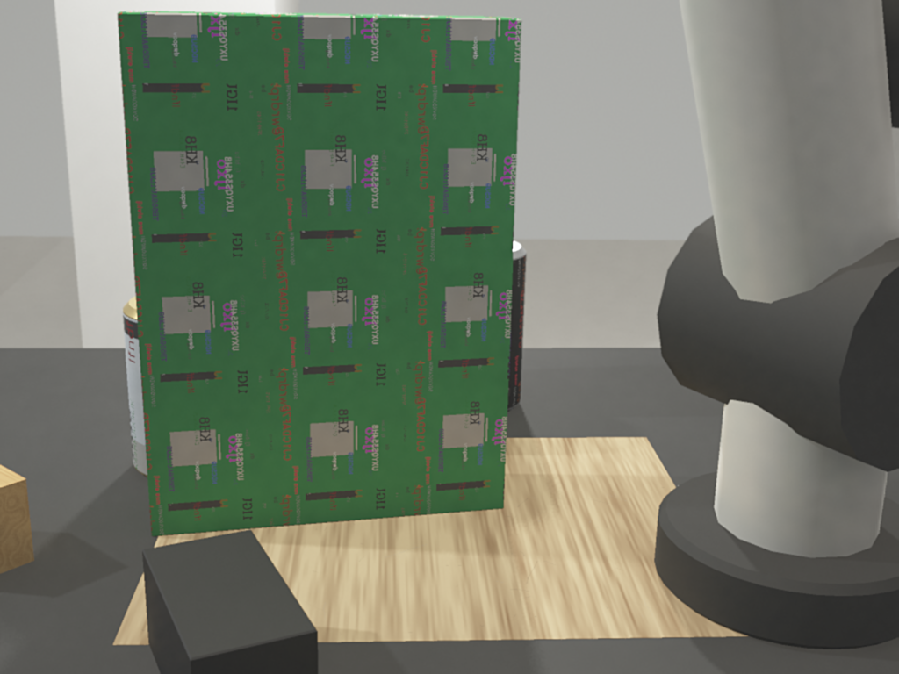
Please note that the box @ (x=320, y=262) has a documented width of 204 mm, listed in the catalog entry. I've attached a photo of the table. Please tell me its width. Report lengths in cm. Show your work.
Real size ≈ 20.4 cm (as stated)
There's nothing to calculate: the width is 20.4 cm.
